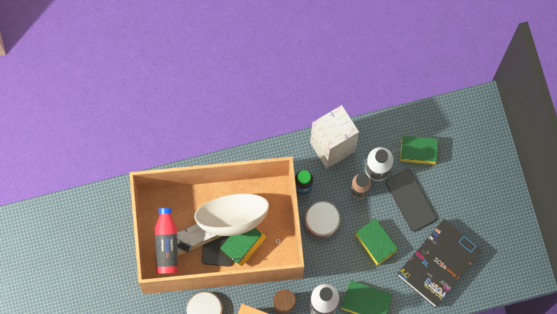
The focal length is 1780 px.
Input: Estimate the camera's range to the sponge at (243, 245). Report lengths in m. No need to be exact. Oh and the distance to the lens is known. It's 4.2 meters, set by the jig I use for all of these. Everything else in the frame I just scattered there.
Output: 4.2
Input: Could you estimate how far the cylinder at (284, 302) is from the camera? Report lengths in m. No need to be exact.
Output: 4.2
